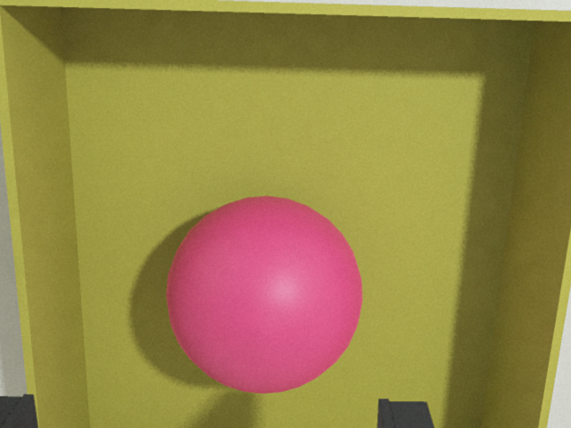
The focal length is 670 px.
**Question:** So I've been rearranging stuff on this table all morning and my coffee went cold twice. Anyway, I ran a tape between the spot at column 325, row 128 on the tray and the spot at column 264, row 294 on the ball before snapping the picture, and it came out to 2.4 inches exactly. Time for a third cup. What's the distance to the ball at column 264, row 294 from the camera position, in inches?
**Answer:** 6.1 inches.

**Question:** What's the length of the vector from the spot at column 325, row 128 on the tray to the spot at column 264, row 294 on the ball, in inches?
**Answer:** 2.4 inches.

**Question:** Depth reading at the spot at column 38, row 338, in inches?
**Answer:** 6.8 inches.

